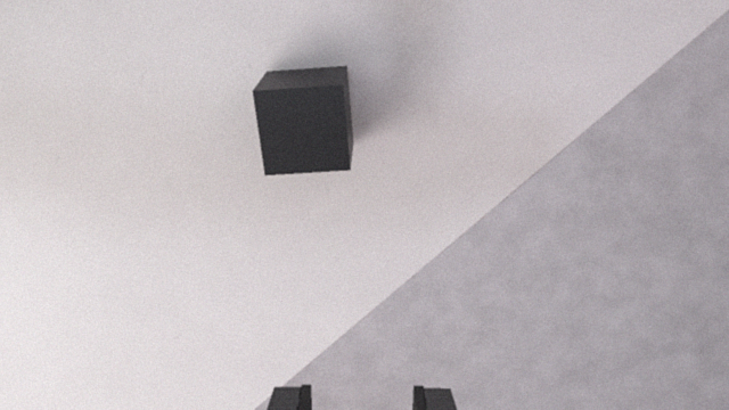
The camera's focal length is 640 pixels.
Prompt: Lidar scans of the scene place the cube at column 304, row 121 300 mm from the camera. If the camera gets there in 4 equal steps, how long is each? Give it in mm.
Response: 75

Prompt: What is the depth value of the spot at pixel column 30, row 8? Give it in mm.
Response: 322

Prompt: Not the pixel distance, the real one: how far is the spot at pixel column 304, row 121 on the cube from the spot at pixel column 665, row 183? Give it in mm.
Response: 1231

